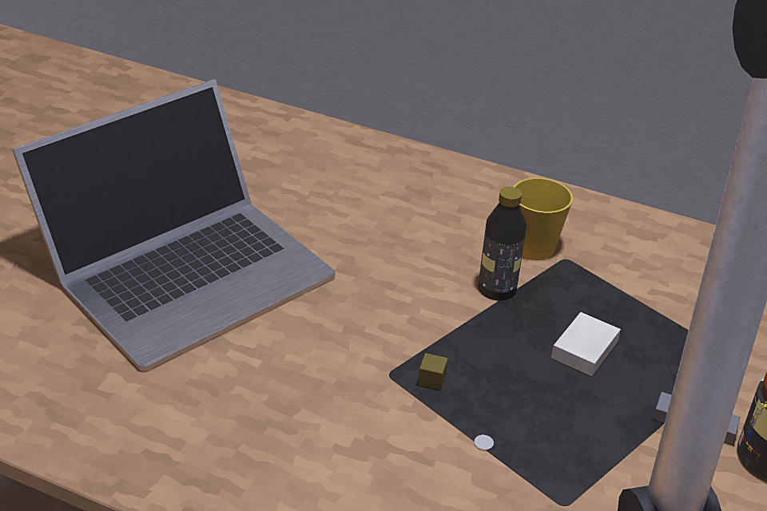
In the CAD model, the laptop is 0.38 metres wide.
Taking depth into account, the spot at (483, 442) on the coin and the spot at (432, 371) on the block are 0.14 metres apart.
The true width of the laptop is 0.38 metres.
